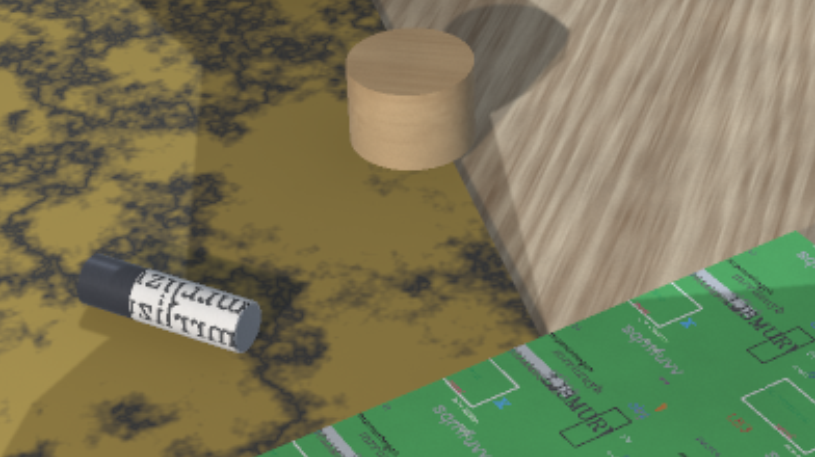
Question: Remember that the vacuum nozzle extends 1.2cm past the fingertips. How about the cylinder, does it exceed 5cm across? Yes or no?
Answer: No.

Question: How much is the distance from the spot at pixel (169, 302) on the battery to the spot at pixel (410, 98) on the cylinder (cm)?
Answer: 10cm.

